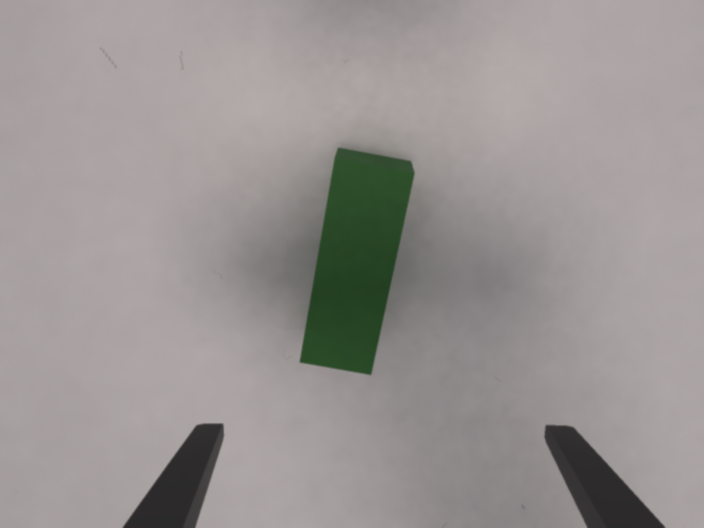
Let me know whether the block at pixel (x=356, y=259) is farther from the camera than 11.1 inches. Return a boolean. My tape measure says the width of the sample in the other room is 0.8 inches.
False
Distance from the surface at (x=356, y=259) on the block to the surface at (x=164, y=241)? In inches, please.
Roughly 3.2 inches.
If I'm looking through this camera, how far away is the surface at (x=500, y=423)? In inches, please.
Its depth is about 11.3 inches.
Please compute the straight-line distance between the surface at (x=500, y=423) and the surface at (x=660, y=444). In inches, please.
Around 2.8 inches, point to point.
